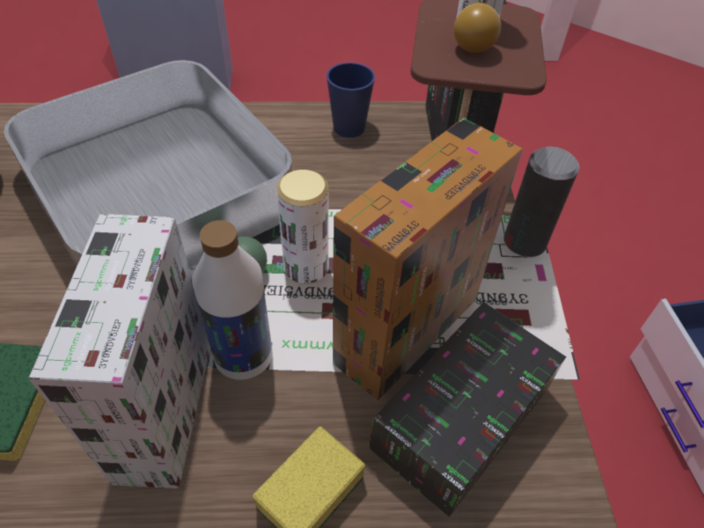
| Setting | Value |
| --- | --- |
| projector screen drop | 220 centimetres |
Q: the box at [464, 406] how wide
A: 9.7 centimetres, roughly.
